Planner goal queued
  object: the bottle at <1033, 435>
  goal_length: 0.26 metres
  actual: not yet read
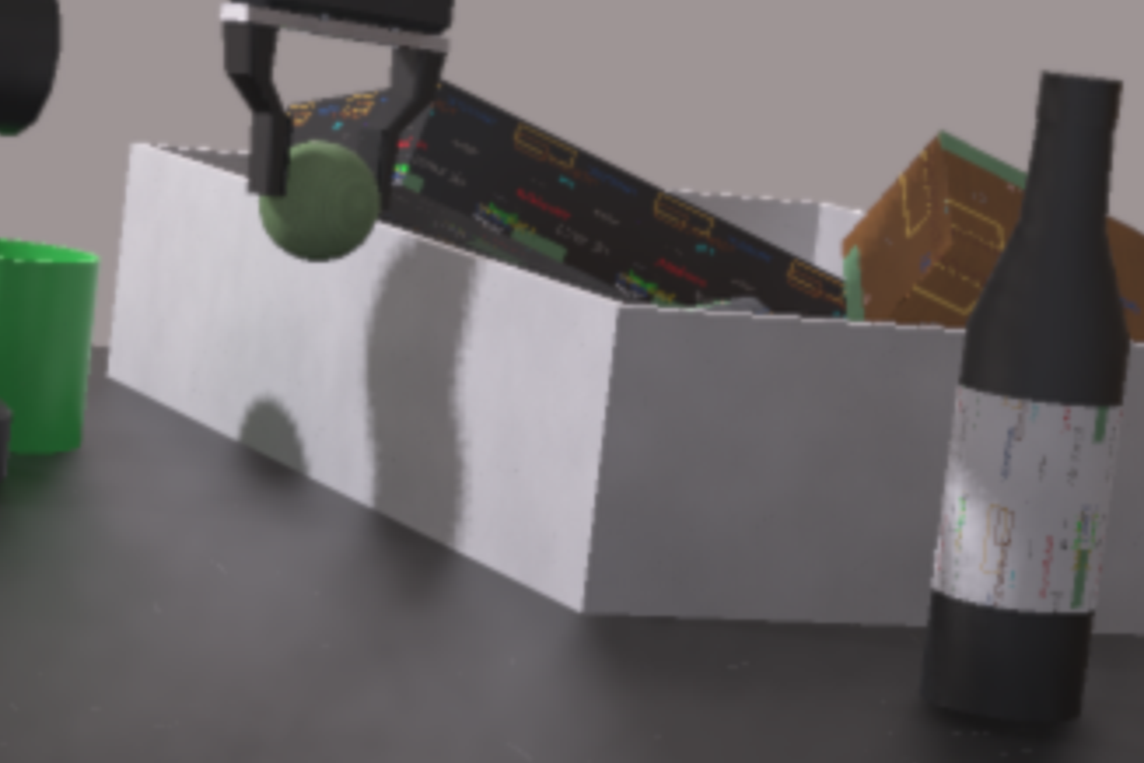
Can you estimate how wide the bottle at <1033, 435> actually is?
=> 0.06 metres
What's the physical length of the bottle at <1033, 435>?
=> 0.23 metres
